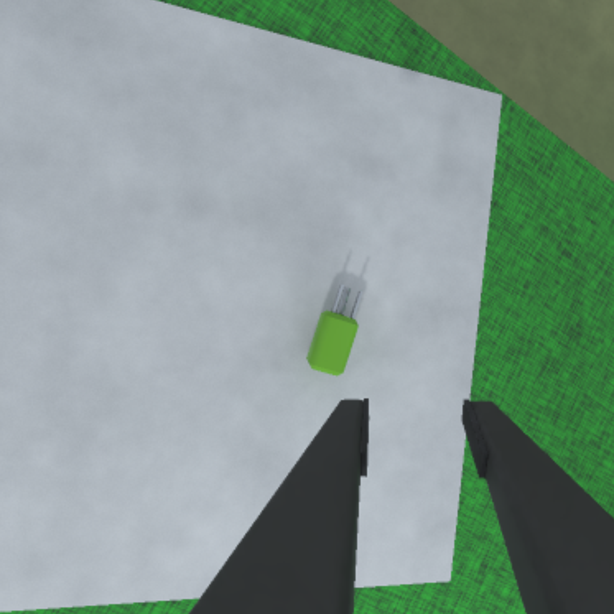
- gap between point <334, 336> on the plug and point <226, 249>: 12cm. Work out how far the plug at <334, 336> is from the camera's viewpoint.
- 32cm.
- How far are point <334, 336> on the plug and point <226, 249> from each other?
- 12cm.
